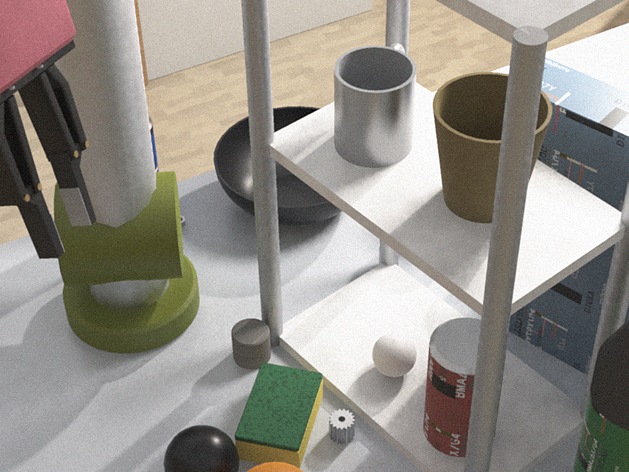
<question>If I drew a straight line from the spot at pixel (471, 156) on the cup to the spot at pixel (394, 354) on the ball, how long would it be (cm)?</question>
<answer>28.8</answer>
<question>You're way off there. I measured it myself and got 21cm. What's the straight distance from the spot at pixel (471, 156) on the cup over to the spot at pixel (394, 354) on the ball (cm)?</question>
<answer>21</answer>
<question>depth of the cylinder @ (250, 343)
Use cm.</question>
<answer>85.6</answer>
